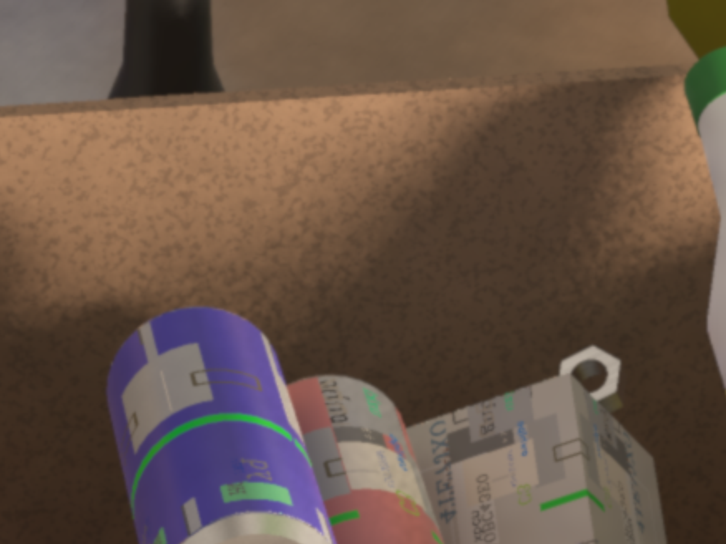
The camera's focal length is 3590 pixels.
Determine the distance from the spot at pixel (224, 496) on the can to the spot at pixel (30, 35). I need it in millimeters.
Around 668 mm
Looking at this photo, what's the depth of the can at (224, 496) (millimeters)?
Around 977 mm
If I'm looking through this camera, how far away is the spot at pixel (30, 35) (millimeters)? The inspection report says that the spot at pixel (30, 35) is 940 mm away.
940 mm
